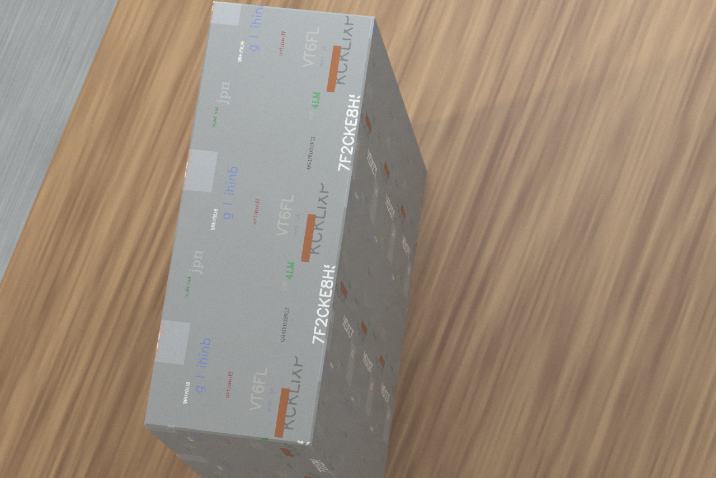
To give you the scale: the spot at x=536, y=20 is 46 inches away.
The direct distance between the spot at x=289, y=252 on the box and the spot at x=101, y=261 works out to 10 inches.
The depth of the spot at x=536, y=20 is 46 inches.
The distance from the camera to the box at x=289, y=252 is 37 inches.
